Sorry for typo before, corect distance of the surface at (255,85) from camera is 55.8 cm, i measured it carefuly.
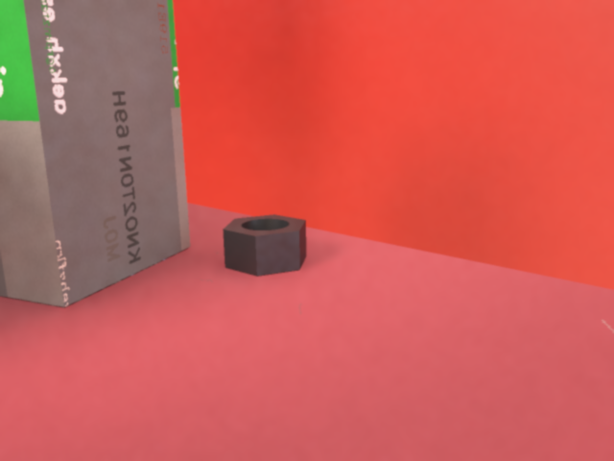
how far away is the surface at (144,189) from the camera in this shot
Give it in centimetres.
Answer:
That's 17.9 cm.
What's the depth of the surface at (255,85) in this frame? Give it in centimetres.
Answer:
That's 55.8 cm.
